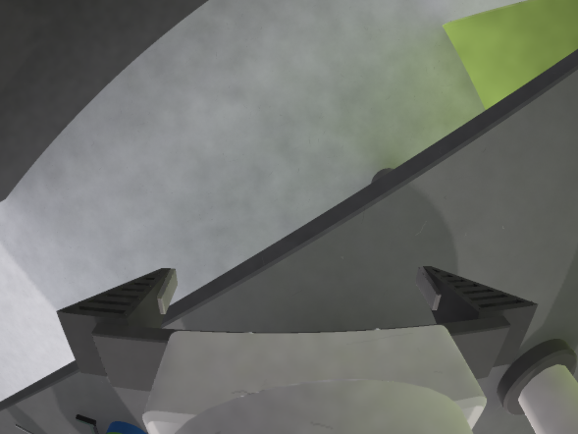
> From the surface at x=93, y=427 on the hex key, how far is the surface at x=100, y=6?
roughly 22 inches
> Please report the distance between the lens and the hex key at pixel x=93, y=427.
roughly 11.8 inches
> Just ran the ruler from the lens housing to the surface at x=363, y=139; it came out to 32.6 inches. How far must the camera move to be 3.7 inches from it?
28.9 inches
